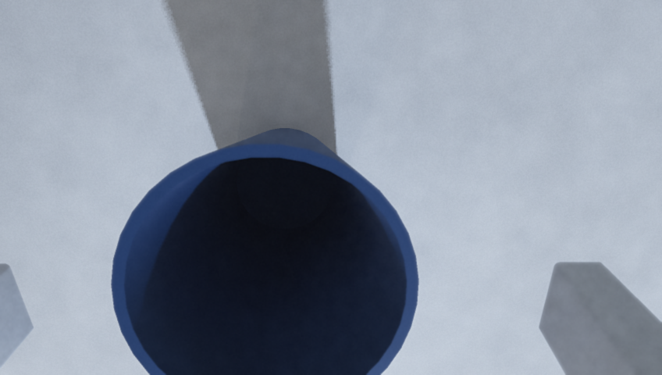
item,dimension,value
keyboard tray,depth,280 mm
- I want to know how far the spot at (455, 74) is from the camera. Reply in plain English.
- The spot at (455, 74) is at a depth of 213 mm.
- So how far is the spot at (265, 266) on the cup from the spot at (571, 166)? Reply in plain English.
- The segment joining the spot at (265, 266) on the cup and the spot at (571, 166) has a length of 159 mm.
